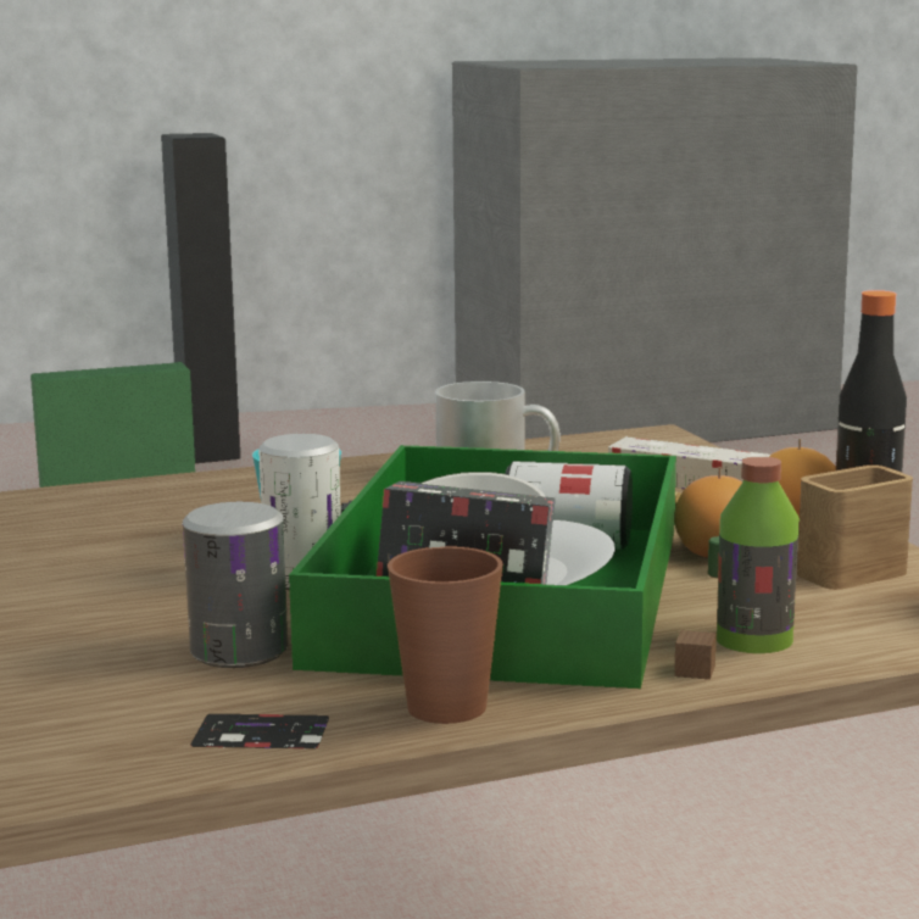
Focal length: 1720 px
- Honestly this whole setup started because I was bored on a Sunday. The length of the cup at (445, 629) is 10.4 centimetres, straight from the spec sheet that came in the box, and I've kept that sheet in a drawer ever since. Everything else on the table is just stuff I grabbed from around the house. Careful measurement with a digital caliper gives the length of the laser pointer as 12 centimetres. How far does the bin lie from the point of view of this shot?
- 120.8 centimetres from the camera.
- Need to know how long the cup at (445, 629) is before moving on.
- 10.4 centimetres end to end.
